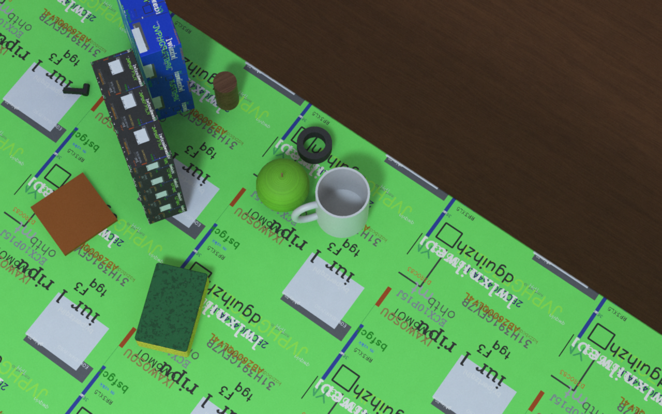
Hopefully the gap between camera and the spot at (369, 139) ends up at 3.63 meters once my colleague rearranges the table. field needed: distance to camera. About 2.94 meters
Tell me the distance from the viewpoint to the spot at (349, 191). About 2 meters
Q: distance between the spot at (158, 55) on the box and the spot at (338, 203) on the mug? About 0.33 meters
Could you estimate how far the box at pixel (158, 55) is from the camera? About 1.85 meters
